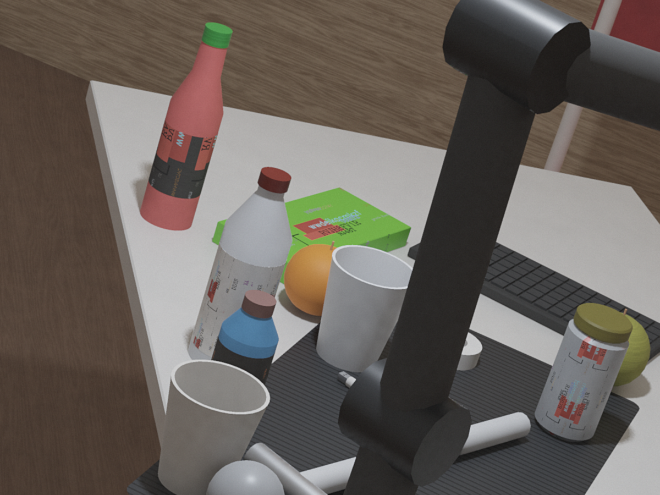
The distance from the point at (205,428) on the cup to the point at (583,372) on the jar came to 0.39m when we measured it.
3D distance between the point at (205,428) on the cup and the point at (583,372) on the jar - 0.39m.
